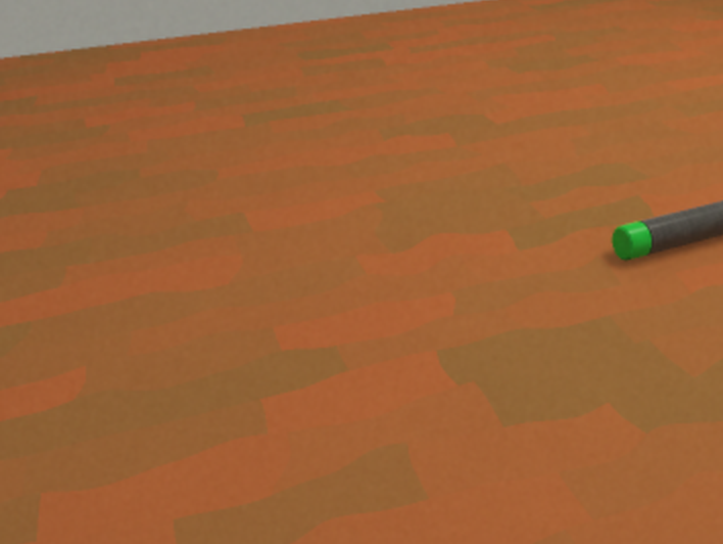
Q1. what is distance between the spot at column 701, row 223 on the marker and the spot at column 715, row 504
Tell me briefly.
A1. approx 0.184 m

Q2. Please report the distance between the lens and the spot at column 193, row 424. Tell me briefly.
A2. 0.305 m.

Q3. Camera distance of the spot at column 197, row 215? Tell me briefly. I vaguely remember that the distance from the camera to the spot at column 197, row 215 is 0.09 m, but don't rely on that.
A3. 0.472 m or so.

